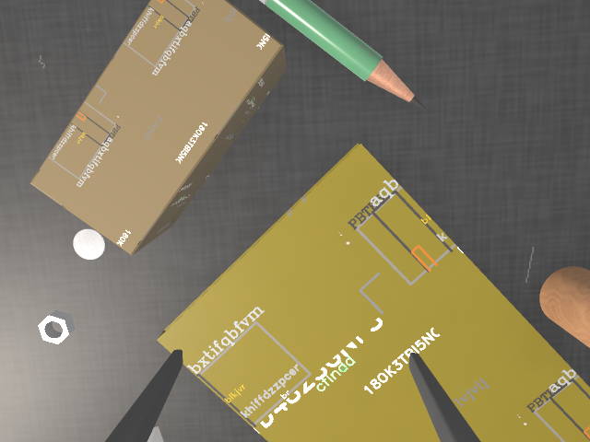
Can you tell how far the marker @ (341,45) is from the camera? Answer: ~0.236m
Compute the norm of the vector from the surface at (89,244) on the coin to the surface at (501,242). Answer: ~0.238m
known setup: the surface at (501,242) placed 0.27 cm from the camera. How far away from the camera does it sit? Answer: It looks closer to 0.27m, so I'd double-check that 0.27 cm.
